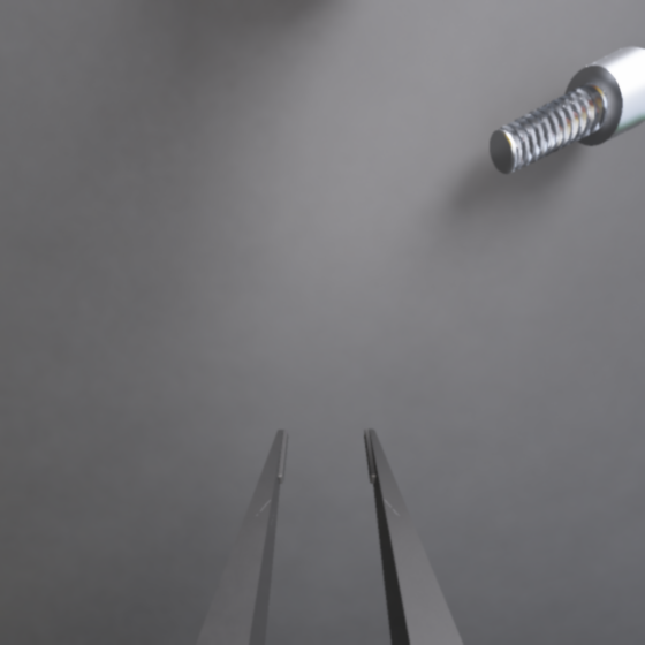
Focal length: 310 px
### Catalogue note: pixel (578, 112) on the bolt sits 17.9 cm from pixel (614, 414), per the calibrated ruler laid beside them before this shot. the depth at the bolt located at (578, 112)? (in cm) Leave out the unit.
11.4

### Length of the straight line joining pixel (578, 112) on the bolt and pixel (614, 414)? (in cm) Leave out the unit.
17.9

